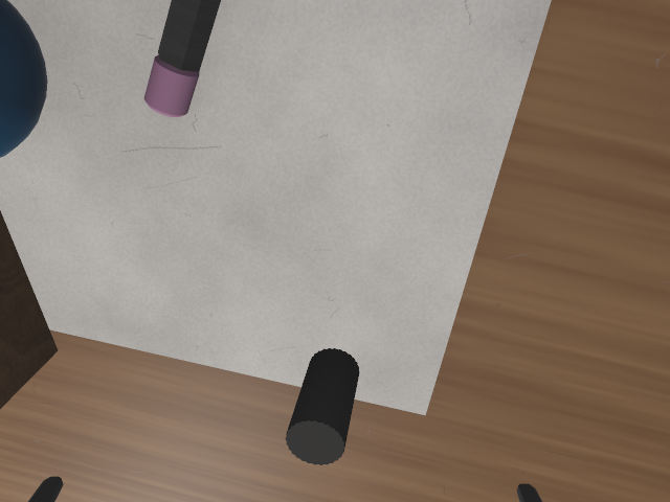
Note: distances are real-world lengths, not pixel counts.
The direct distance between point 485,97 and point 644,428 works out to 4 inches.
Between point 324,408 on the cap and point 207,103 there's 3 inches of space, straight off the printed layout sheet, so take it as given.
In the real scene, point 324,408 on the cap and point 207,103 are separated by 3 inches, point to point.
